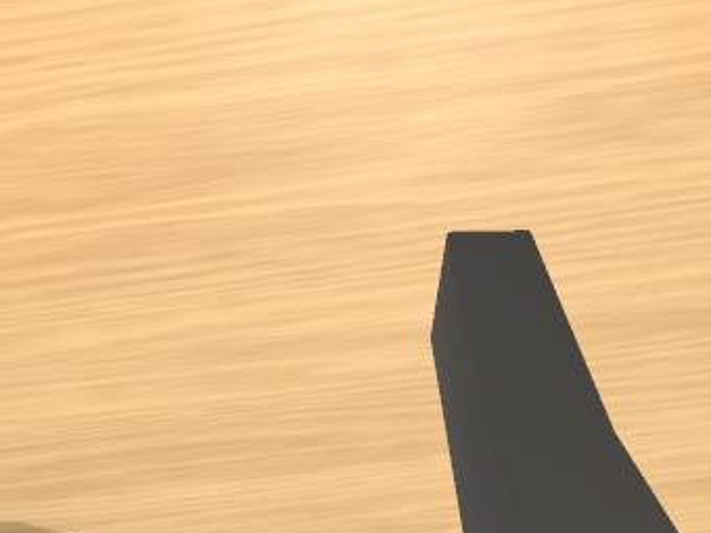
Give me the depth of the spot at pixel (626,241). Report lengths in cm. Around 19 cm.
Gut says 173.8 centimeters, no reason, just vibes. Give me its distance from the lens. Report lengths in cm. Depth: 19 cm.
